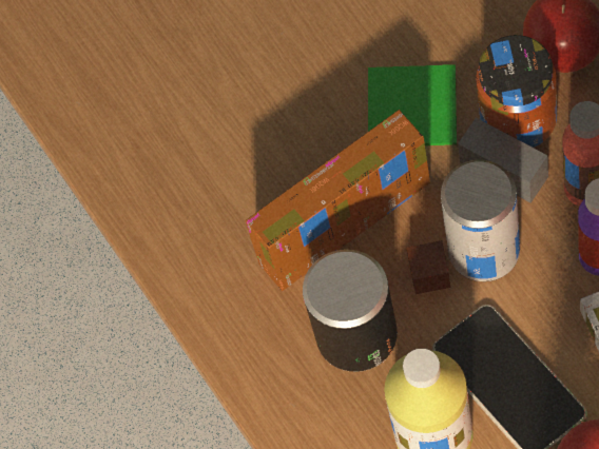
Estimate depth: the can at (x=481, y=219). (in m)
About 1.98 m.
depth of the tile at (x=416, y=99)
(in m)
About 2.15 m.
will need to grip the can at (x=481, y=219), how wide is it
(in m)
About 0.06 m.
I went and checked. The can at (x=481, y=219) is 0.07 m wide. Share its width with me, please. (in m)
0.07 m.
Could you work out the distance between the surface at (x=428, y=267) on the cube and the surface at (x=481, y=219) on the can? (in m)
About 0.11 m.
